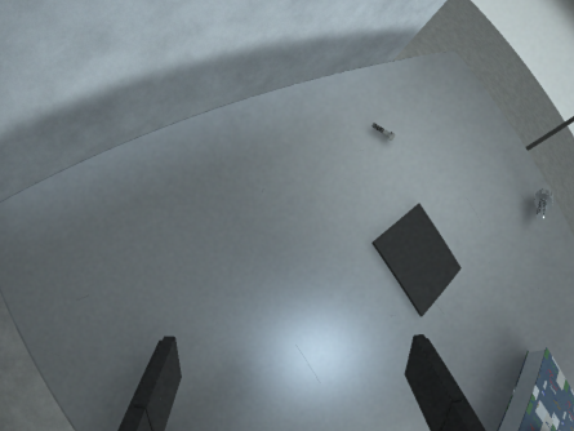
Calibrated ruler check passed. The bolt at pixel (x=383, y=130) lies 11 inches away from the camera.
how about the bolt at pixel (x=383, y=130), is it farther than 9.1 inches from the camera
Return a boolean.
True
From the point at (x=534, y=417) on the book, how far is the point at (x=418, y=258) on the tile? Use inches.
Roughly 6.9 inches.
